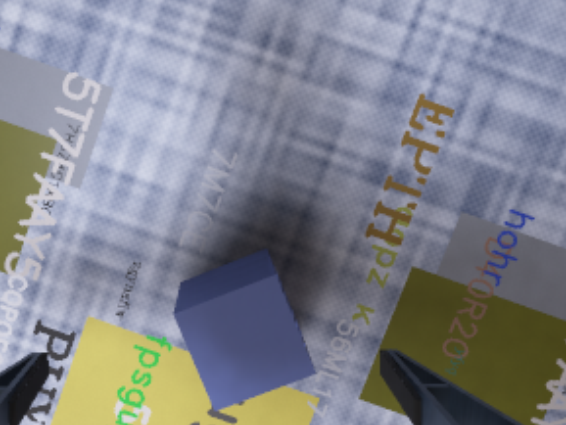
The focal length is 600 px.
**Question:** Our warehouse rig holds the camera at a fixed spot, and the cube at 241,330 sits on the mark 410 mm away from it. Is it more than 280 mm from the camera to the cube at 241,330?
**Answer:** Yes

